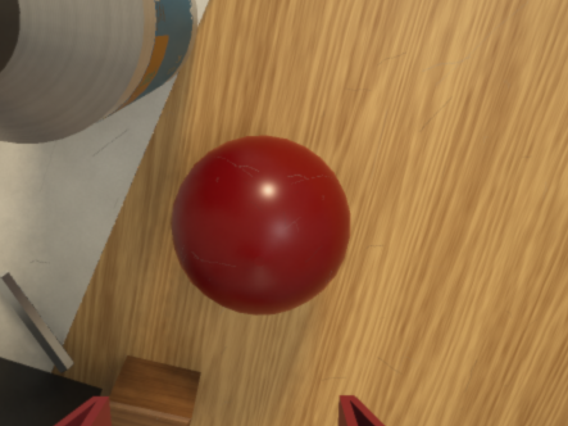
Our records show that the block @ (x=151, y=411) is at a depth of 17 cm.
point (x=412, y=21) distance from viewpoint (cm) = 16
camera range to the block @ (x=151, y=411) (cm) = 17
